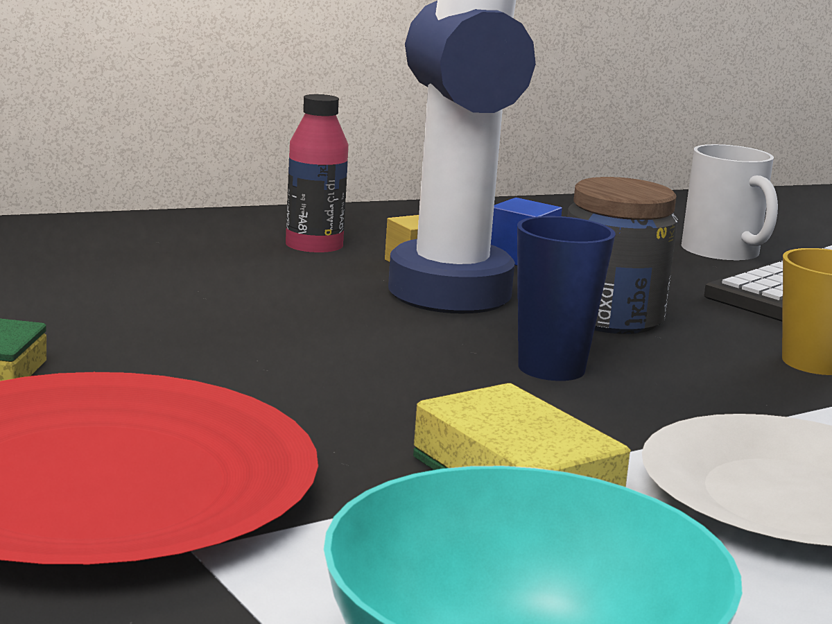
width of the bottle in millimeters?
Around 50 mm across.
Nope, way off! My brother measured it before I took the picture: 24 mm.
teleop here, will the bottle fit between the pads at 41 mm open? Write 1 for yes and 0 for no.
1
